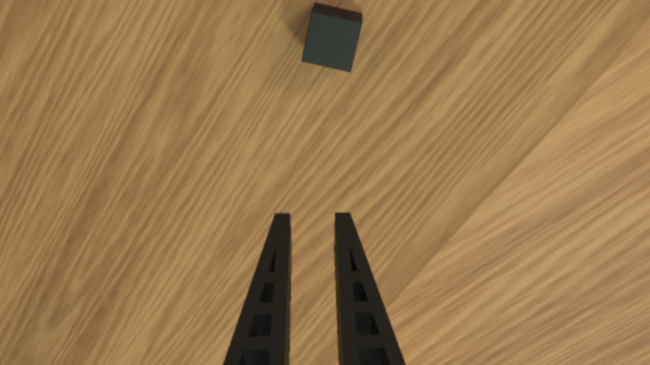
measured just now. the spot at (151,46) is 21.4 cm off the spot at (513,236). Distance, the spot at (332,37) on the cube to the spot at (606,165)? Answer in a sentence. I get 15.7 cm.
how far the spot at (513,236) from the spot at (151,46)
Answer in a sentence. It comes to 21.4 cm.
